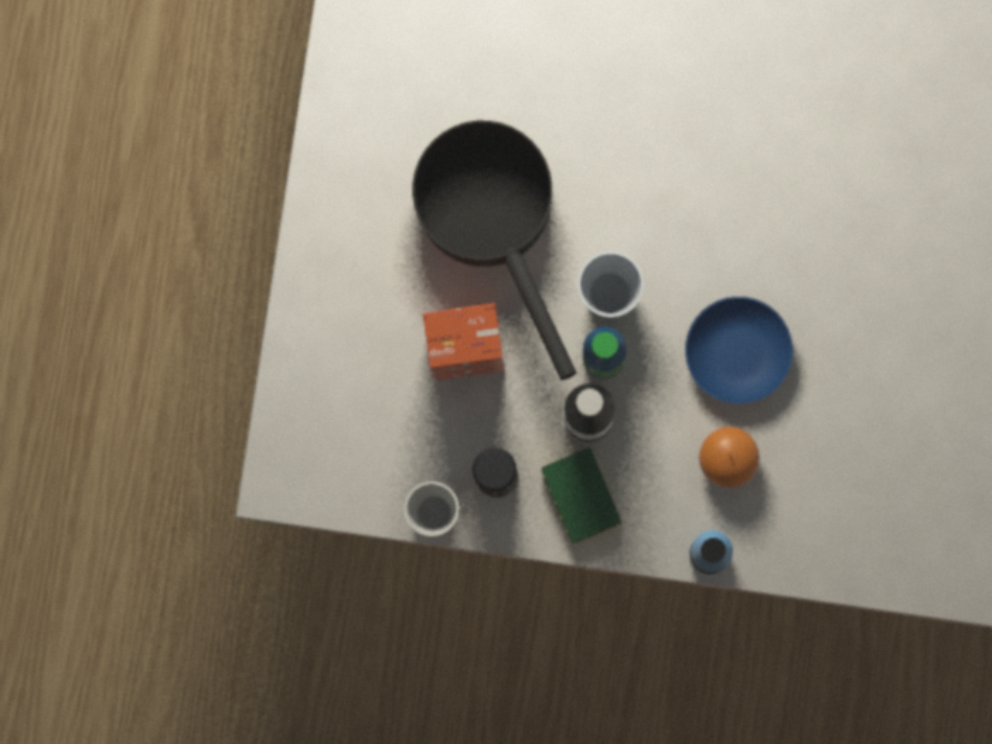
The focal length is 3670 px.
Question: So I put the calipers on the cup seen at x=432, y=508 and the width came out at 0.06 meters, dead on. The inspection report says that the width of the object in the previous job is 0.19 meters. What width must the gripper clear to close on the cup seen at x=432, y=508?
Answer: Width-wise, the cup seen at x=432, y=508 comes in at 0.06 meters.

